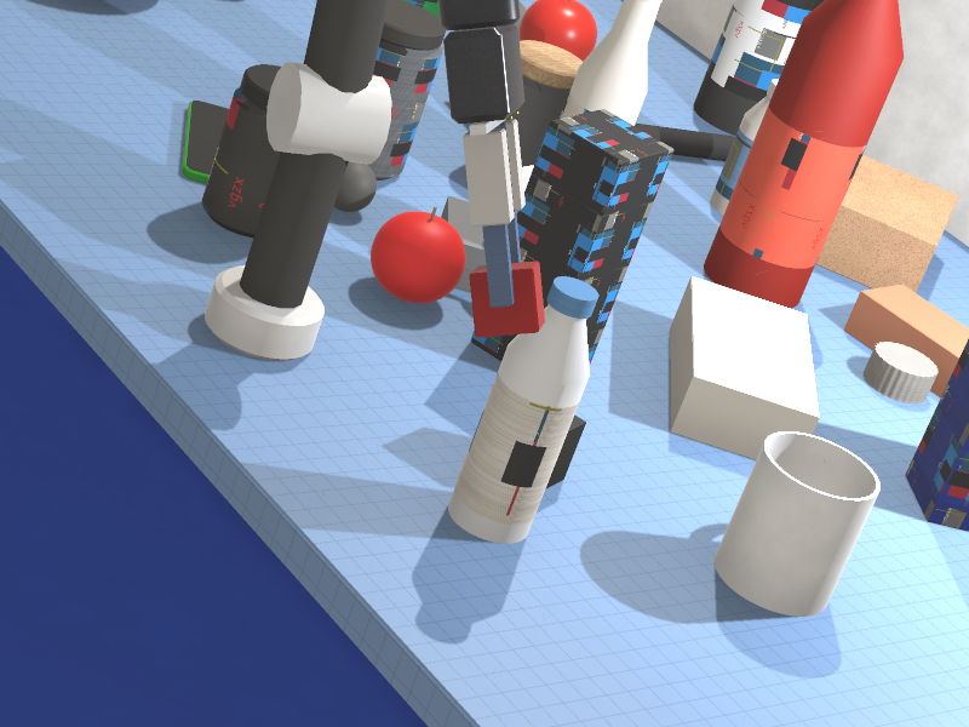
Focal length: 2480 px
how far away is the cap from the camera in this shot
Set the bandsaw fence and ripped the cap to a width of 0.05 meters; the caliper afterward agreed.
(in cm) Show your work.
Physical size = 5.0 cm (from the question)
Opposite edges: (870, 359), (931, 386)
Size in the image = sqrt((931 - 870)**2 + (386 - 359)**2) = 67 px
Depth = focal length * physical size / size in the image = 2480 * 5.0 / 67 = 185.1 cm
